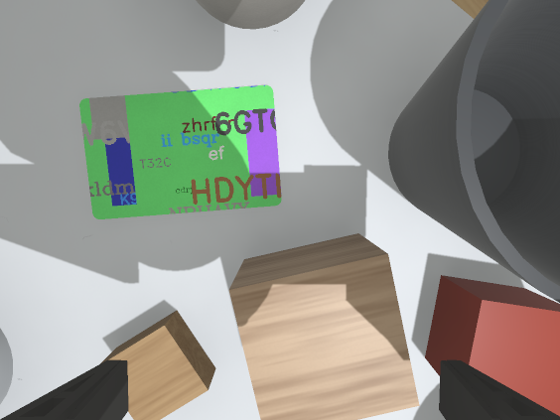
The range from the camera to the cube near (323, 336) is 5.5 inches.
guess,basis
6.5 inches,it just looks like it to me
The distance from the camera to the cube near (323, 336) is 5.5 inches.
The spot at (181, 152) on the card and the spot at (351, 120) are 3.1 inches apart.
